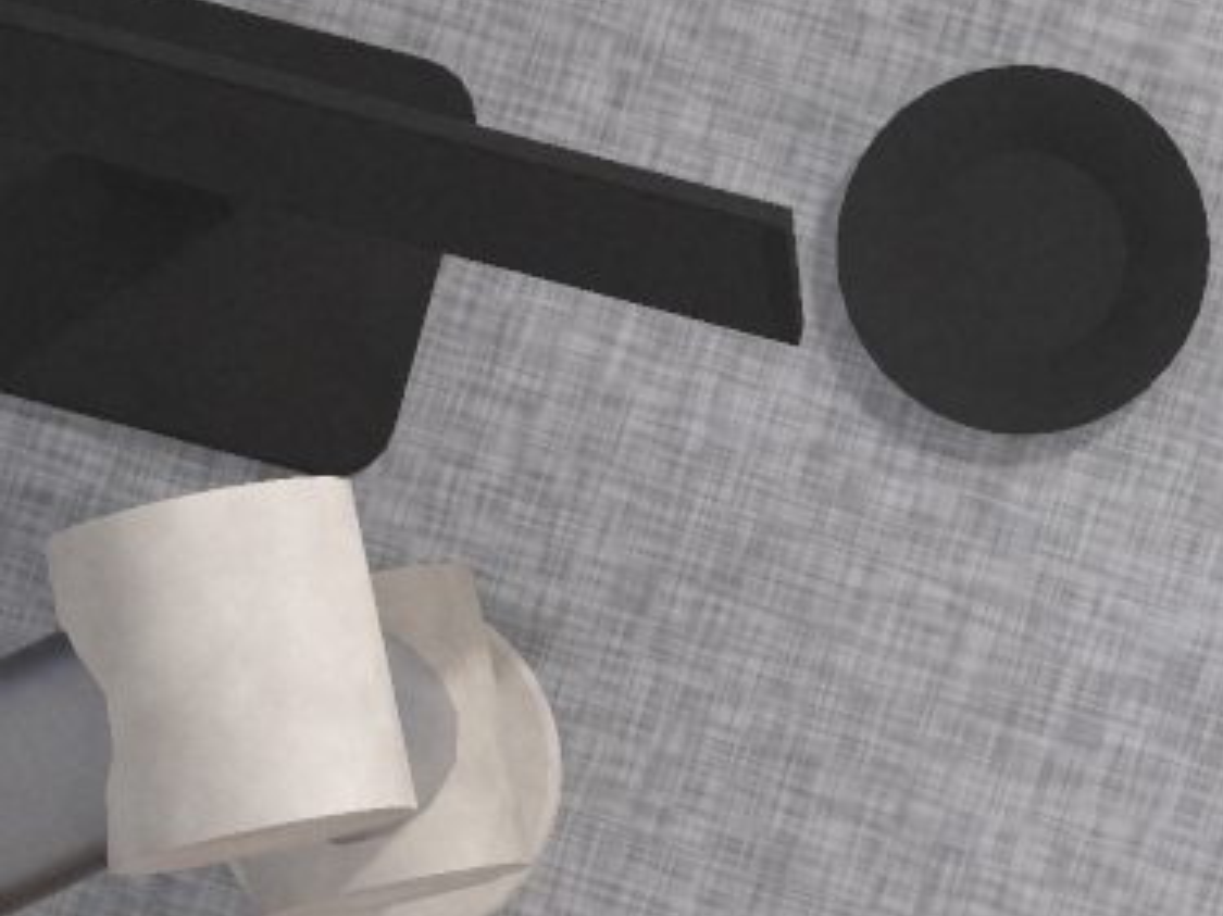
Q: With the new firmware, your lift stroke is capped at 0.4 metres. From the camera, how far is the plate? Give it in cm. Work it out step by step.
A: Actual size ≈ 14.5 cm
Endpoints: (859, 331), (1189, 166)
Size in pixels = sqrt((1189 - 859)^2 + (331 - 166)^2) = 369 px
Focal length ≈ 9640 px
Distance = focal length * actual size / size in pixels = 9640 * 14.5 / 369 = 378.8 cm
